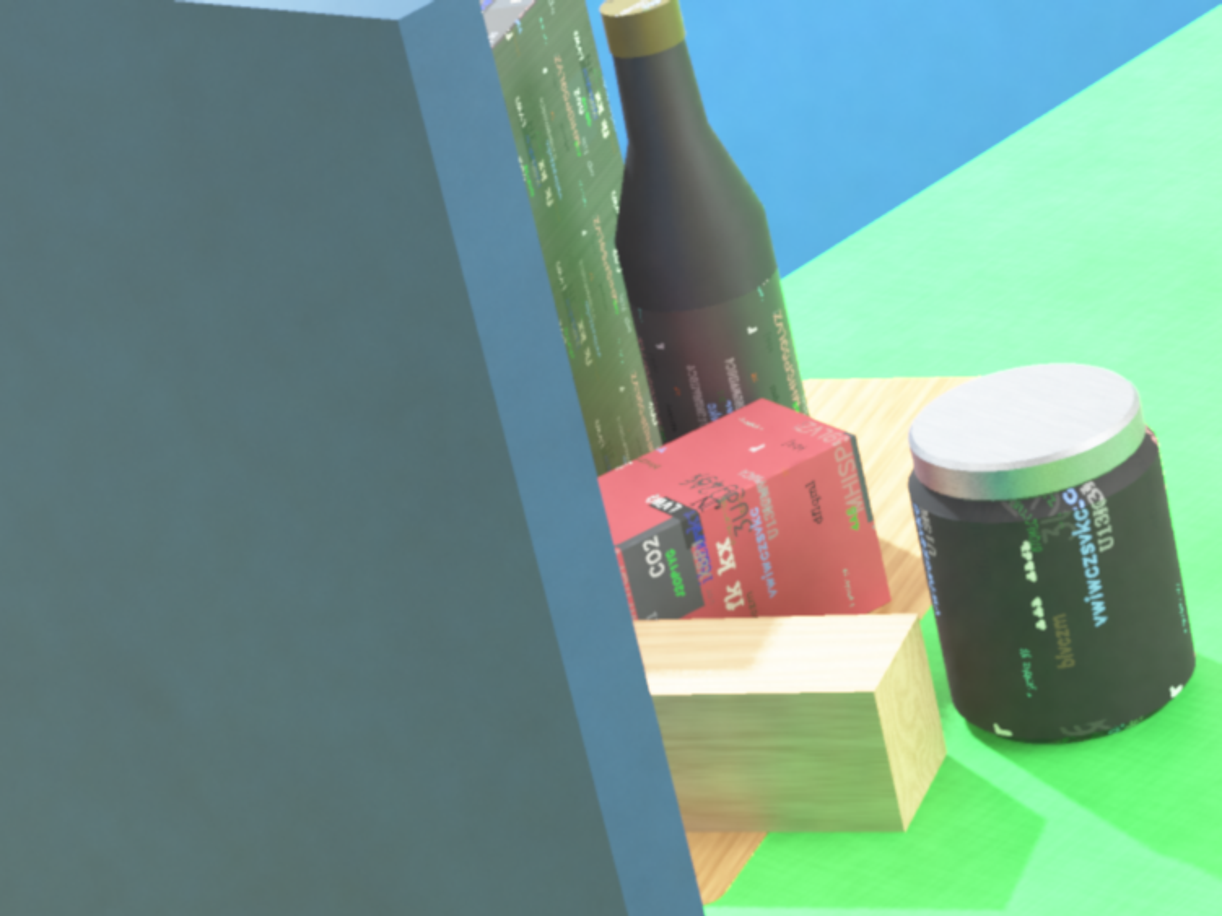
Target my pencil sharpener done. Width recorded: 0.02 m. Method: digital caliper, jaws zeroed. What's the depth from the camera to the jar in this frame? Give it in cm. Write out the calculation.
Physical span ~ 8.7 cm
Edge pixels: (925, 579), (1173, 530)
Span in the image = sqrt((1173 - 925)**2 + (579 - 530)**2) = 253 px
Focal length ~ 3760 px
Distance = focal length * physical span / span in the image = 3760 * 8.7 / 253 = 129.3 cm
